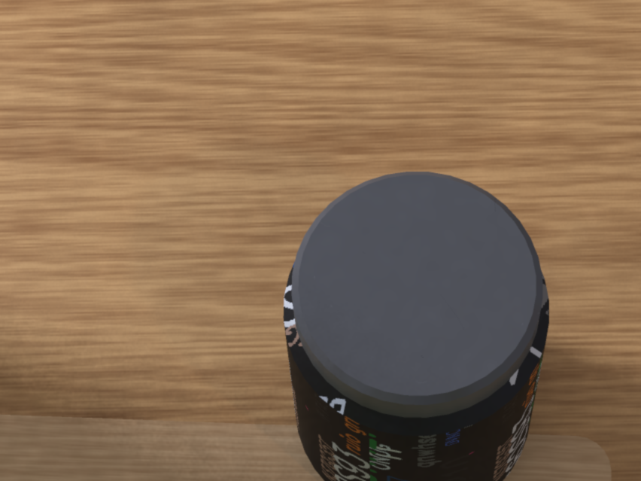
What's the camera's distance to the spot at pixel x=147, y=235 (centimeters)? 73.3 centimetres.
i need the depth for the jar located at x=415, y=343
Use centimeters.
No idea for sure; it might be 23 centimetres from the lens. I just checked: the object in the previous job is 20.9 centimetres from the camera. 59.4 centimetres.
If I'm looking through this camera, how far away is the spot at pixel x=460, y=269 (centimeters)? 60.3 centimetres.
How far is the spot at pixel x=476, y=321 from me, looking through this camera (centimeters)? 59.6 centimetres.
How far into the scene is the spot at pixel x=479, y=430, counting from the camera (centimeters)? 61.4 centimetres.
